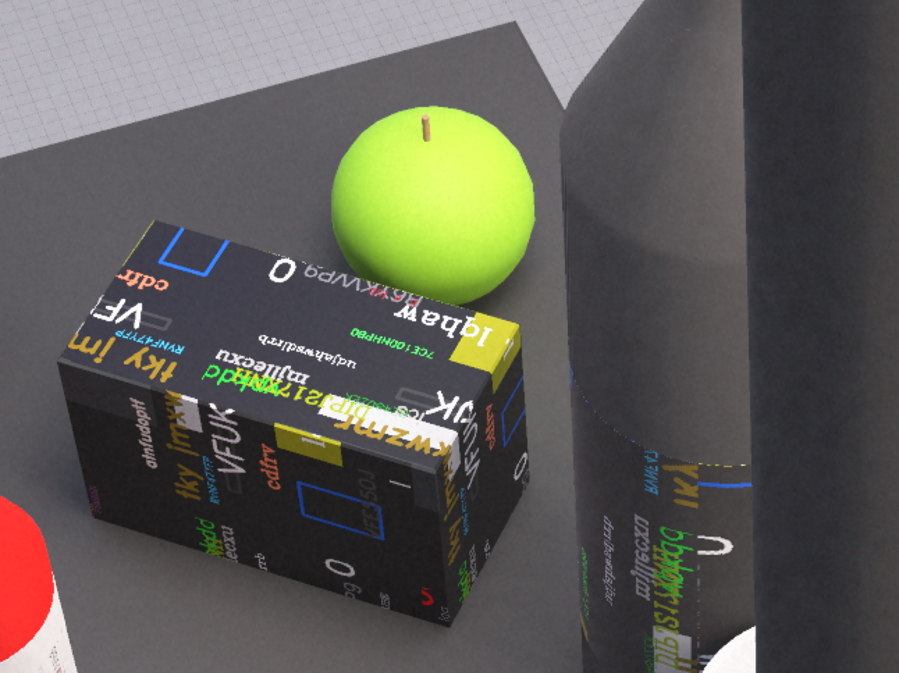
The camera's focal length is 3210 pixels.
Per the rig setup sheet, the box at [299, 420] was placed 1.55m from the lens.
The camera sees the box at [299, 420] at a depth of 1.55m.
